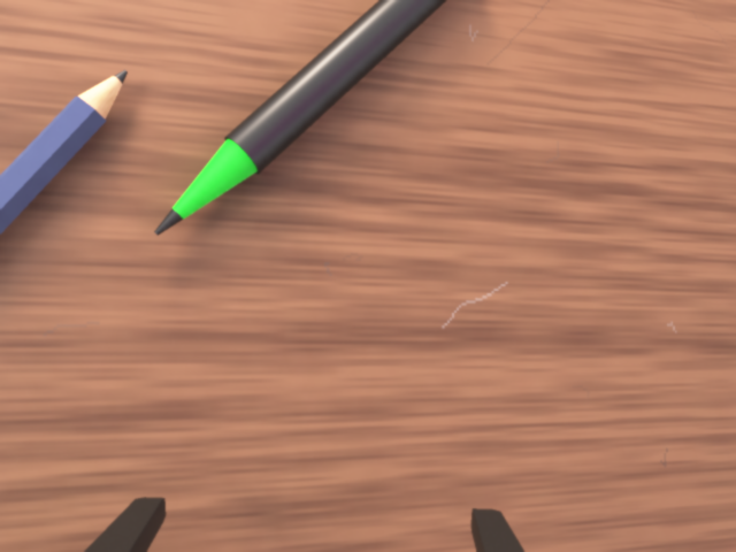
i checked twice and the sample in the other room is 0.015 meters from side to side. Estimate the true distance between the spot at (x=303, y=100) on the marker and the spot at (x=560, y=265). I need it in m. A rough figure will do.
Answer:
0.09
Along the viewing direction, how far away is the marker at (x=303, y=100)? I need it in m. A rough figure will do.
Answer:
0.14
